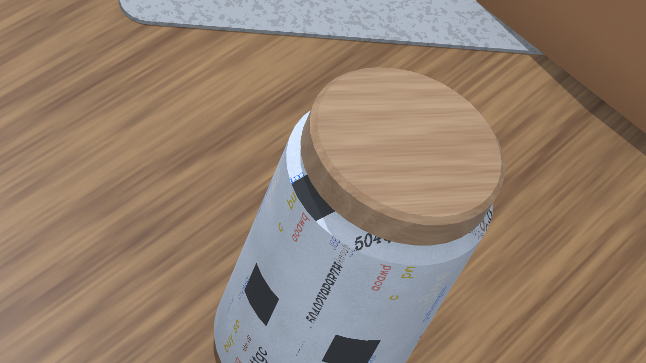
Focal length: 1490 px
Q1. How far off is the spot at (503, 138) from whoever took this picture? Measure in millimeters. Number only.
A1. 704

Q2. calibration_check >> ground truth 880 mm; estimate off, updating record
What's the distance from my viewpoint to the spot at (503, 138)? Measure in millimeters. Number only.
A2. 880

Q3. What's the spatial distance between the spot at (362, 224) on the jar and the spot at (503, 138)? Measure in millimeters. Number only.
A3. 296

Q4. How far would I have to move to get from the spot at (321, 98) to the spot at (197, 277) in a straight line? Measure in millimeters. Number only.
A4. 164

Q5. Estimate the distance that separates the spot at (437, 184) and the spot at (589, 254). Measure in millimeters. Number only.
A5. 256

